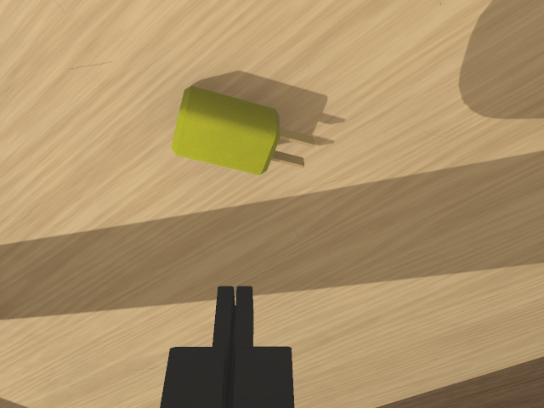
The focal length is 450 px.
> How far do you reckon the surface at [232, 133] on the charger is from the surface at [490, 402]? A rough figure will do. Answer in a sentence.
Going straight from the surface at [232, 133] on the charger to the surface at [490, 402] covers 2.52 metres.
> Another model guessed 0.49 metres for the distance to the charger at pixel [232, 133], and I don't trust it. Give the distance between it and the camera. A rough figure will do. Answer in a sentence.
The charger at pixel [232, 133] is at a depth of 0.19 metres.
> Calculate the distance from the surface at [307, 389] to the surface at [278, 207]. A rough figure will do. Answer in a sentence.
In the real scene, the surface at [307, 389] and the surface at [278, 207] are separated by 0.23 metres, point to point.
